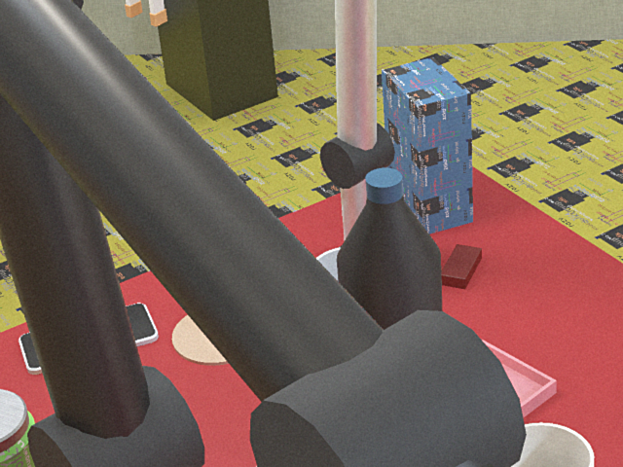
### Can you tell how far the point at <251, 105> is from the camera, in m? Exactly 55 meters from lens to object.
55 meters can't be right. It looks like about 3.842 meters.

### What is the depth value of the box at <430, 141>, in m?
1.534 meters

